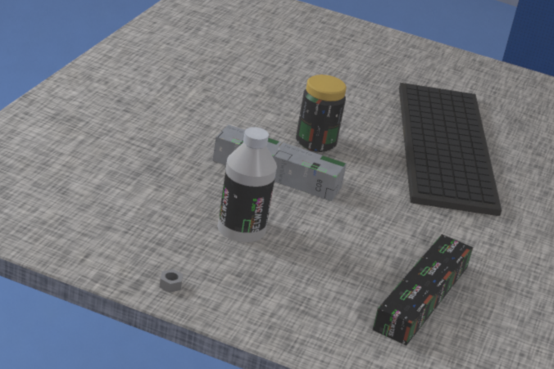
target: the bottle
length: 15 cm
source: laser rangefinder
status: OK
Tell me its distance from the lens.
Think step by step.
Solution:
Real span = 15.0 cm (from the question)
Edge pixels: (239, 240), (257, 127)
Span in pixels = sqrt((257 - 239)^2 + (240 - 127)^2) = 114 px
Focal length ≈ 1140 px
Depth = focal length * real span / span in pixels = 1140 * 15.0 / 114 = 150.0 cm
